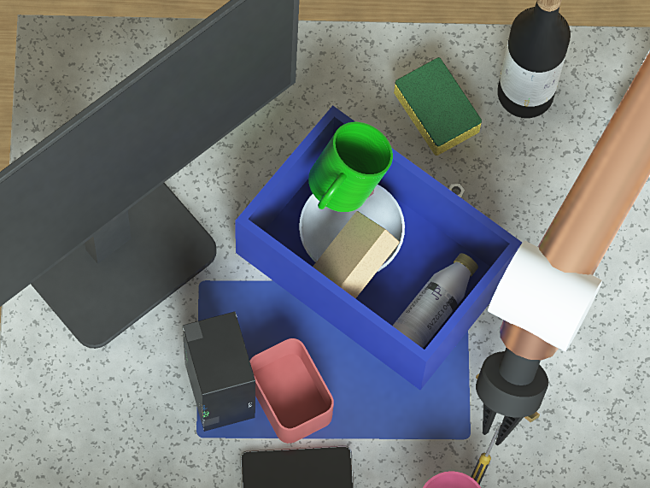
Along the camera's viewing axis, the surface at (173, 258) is 11.2 feet out.
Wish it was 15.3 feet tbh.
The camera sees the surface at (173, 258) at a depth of 11.2 feet.
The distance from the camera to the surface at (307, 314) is 11.1 feet.
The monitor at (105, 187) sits 10.4 feet from the camera.
